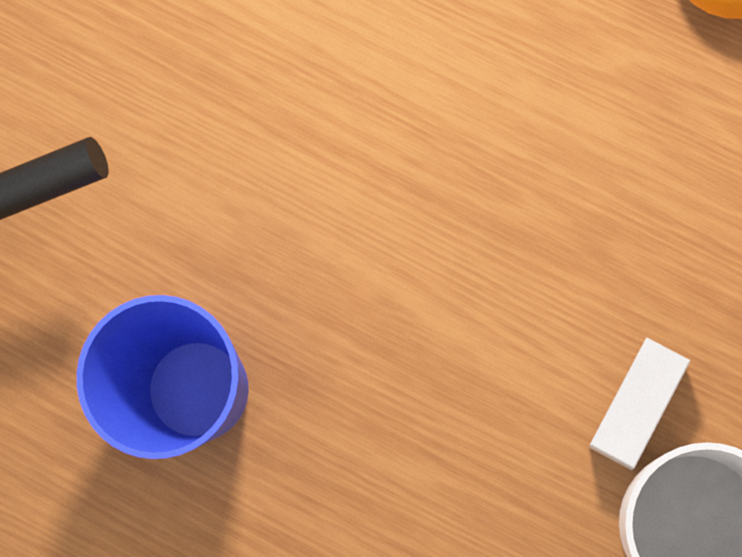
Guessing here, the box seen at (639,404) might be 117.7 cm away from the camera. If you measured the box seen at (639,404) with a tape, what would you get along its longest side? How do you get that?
Distance from the camera ≈ 93.2 cm
Edges: (610, 458), (668, 349)
Size in pixels = √((668 - 610)² + (458 - 349)²) = 123 px
Focal length ≈ 1820 px
True size = distance from the camera · size in pixels / focal length = 93.2 · 123 / 1820 = 6.3 cm
